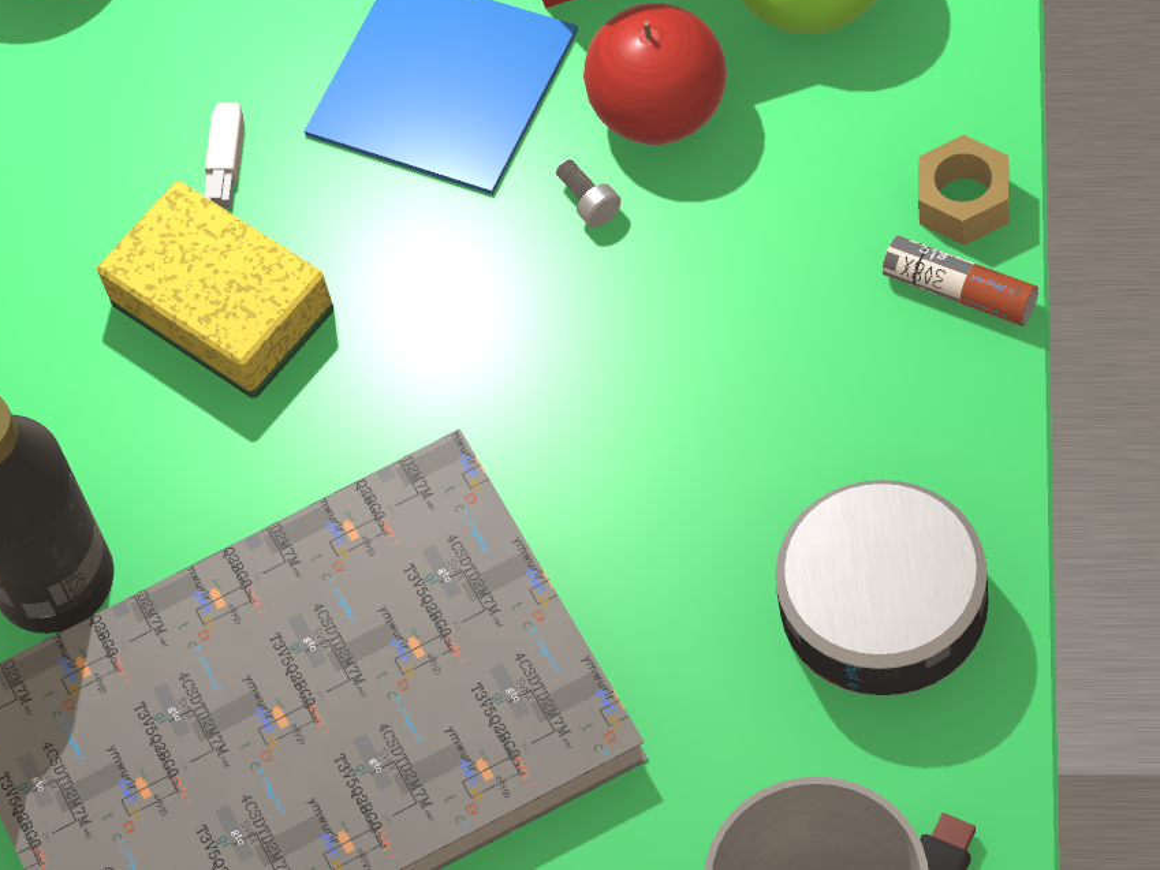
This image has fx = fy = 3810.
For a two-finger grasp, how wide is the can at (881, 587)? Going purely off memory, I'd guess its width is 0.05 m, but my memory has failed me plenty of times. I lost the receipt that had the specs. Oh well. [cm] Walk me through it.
Depth ≈ 153.8 cm
Edges: (778, 597), (986, 578)
Apparent size = √((986 - 778)² + (597 - 578)²) = 209 px
Actual size = depth · apparent size / focal length = 153.8 · 209 / 3810 = 8.4 cm
